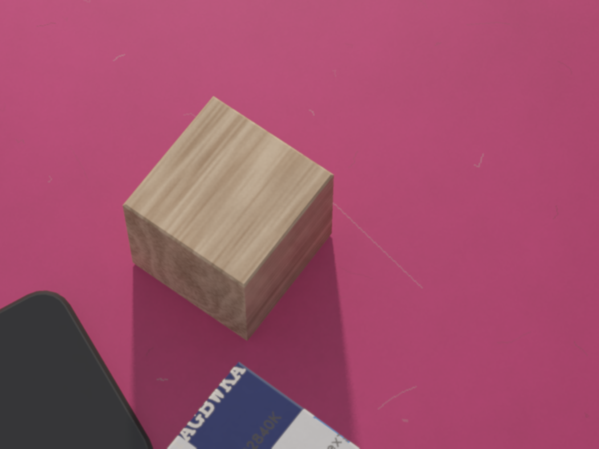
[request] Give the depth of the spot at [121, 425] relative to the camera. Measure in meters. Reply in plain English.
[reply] Measured from the camera, the spot at [121, 425] is 0.647 metres away.
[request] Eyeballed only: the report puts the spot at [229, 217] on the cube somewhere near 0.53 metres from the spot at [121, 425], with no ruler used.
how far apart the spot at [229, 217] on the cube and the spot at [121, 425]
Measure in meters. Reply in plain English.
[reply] Between the spot at [229, 217] on the cube and the spot at [121, 425], the distance is 0.07 metres.
